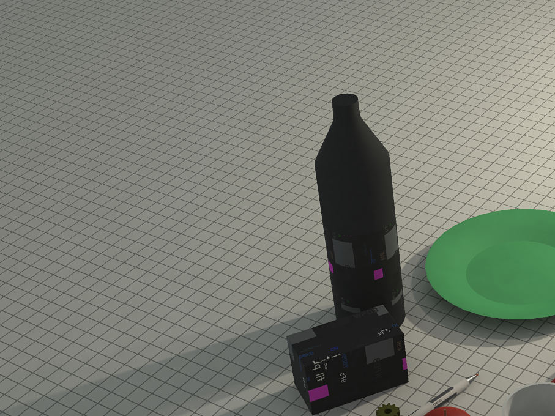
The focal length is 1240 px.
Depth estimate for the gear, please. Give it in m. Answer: 1.4
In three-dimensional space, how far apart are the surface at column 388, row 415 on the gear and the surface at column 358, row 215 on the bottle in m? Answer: 0.23
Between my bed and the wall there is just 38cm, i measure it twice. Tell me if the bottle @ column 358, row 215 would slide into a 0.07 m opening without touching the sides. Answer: no
